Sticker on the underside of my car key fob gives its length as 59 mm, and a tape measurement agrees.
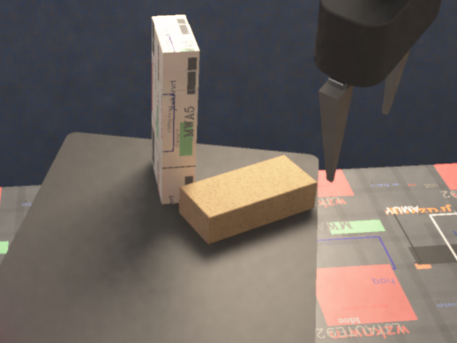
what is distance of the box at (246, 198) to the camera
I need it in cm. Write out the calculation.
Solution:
Actual size ≈ 13.9 cm
Opposite edges: (185, 218), (310, 176)
Apparent size = √((310 − 185)² + (218 − 176)²) = 132 px
Focal length ≈ 810 px
Distance = focal length × actual size ÷ apparent size = 810 × 13.9 ÷ 132 = 85.3 cm
